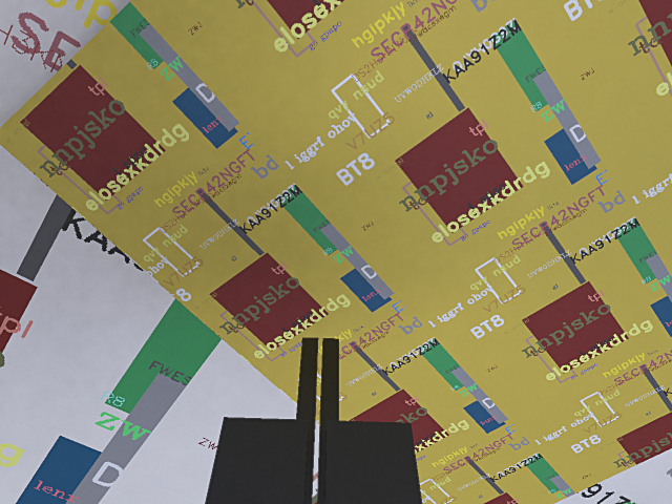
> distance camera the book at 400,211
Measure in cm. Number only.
17.6
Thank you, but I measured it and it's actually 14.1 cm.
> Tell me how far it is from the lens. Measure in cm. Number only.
14.1
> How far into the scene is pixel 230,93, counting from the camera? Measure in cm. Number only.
12.6
